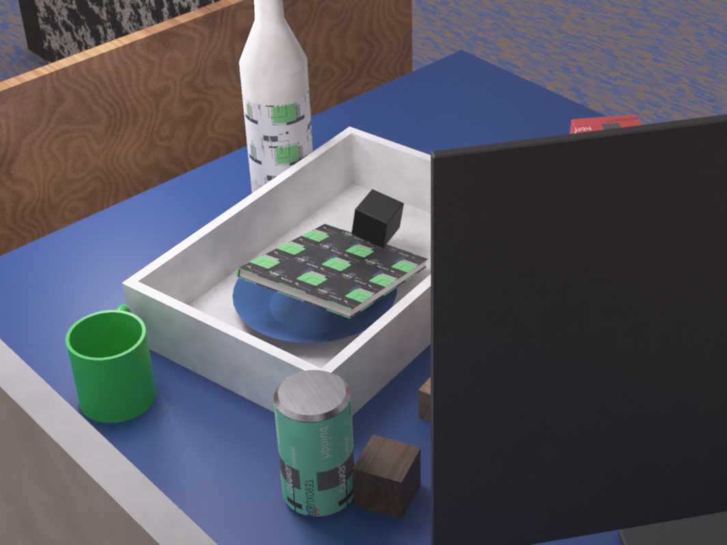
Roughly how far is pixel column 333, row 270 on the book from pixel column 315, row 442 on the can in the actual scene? 29.1 cm
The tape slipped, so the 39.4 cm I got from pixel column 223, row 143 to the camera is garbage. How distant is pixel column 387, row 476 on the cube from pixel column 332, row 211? 48.8 cm
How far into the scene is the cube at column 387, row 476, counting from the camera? 112.8 cm
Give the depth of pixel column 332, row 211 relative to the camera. 154.4 cm
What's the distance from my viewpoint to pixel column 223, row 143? 181.2 cm
